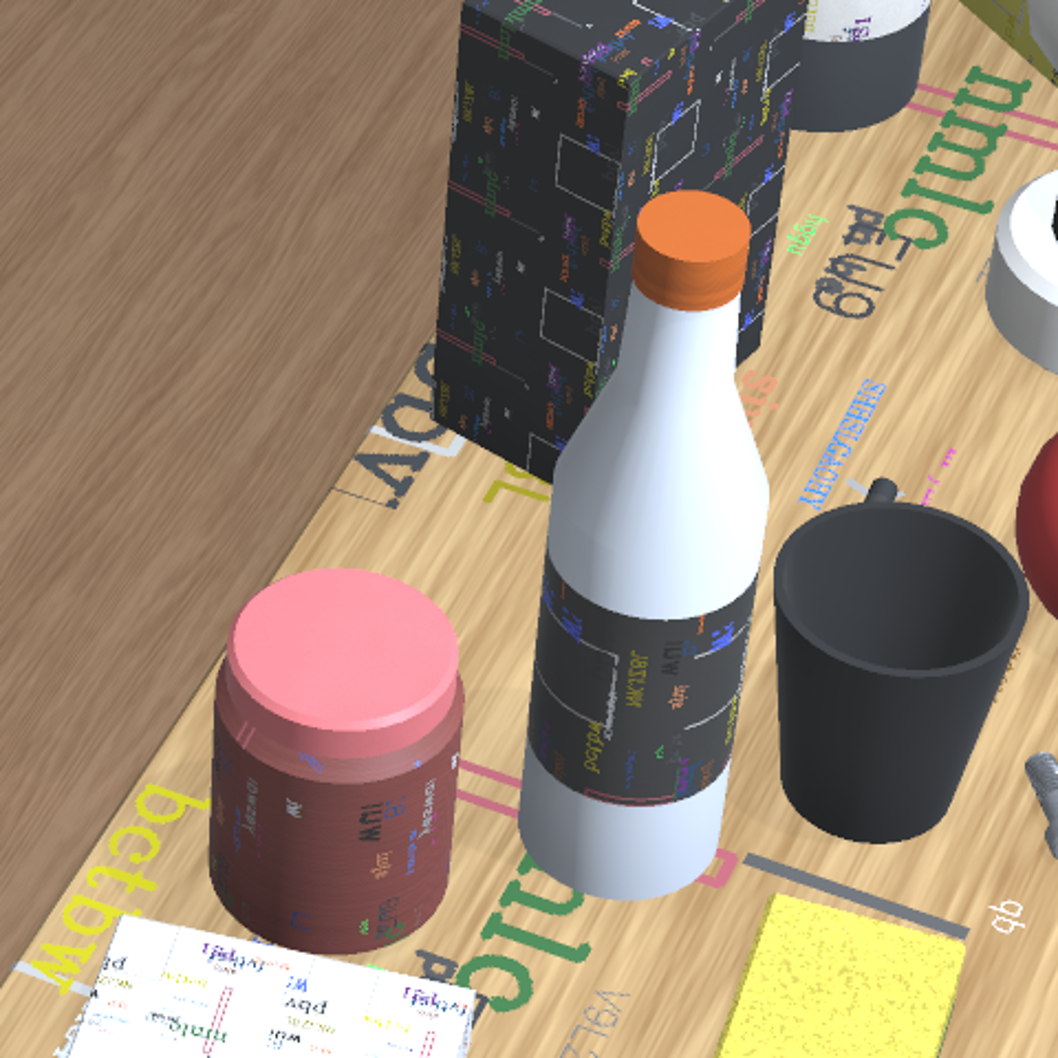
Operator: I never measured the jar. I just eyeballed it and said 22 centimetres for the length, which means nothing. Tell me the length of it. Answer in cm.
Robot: 11 centimeters
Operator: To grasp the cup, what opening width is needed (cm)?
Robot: 7 centimeters
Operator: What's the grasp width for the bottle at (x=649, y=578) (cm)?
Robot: 6 centimeters
